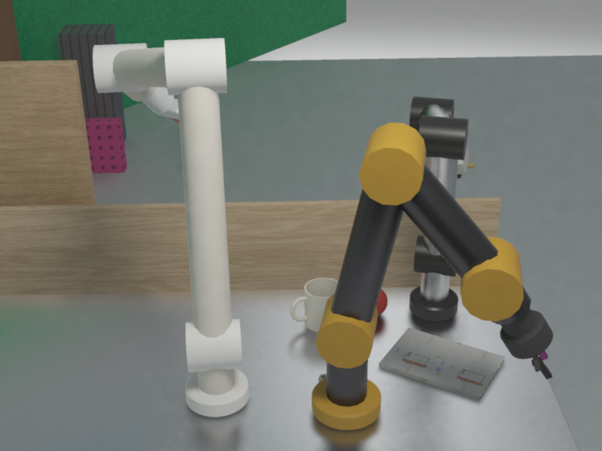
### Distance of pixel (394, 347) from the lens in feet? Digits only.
6

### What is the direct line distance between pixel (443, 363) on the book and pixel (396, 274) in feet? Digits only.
1.6

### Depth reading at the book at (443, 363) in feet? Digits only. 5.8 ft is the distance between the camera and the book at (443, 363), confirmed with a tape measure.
5.8

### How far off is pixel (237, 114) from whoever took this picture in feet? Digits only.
16.9

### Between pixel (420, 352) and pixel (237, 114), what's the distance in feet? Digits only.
11.5

